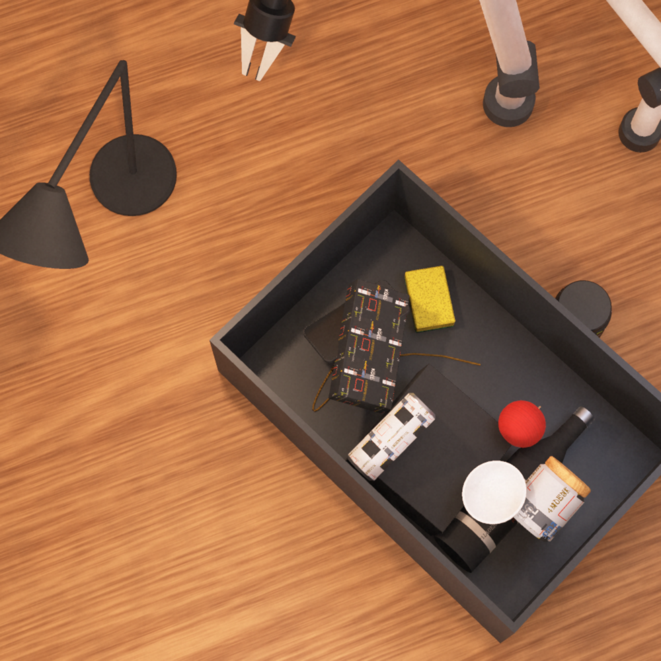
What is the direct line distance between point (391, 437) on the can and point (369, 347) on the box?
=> ~0.15 meters
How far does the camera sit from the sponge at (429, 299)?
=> ~2.24 meters
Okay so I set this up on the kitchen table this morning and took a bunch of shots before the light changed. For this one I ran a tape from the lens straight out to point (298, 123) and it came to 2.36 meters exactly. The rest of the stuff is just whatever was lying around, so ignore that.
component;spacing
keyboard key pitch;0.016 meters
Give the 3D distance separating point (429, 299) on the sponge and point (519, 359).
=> ~0.17 meters
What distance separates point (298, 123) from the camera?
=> 2.36 meters
